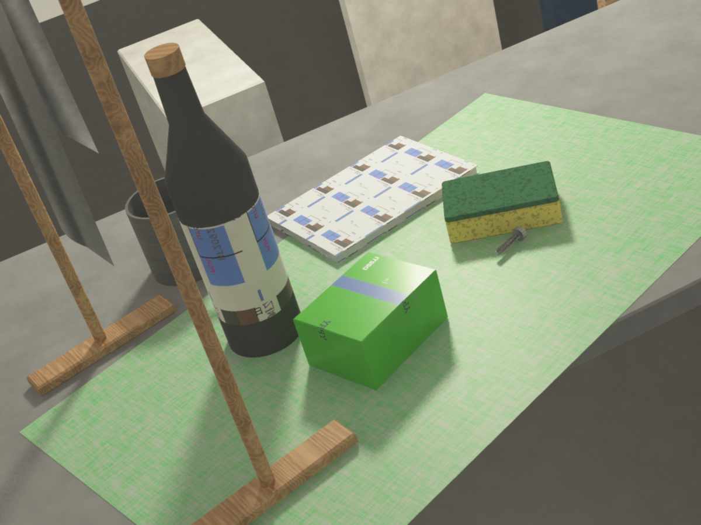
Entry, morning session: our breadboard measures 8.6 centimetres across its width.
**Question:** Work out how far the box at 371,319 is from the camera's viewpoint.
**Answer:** Approximately 92.2 centimetres.

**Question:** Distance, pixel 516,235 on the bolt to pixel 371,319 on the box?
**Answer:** Approximately 21.1 centimetres.

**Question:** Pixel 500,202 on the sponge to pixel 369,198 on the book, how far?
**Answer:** Approximately 17.3 centimetres.

